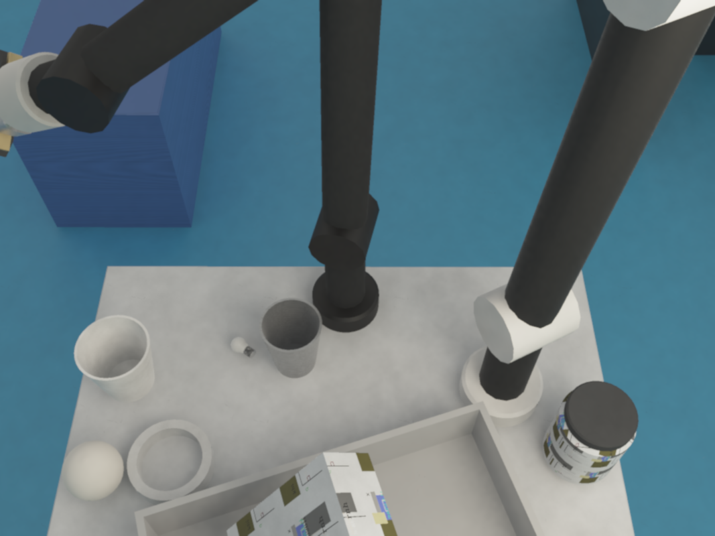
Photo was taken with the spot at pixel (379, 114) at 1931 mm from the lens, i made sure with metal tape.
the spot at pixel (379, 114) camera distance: 1931 mm
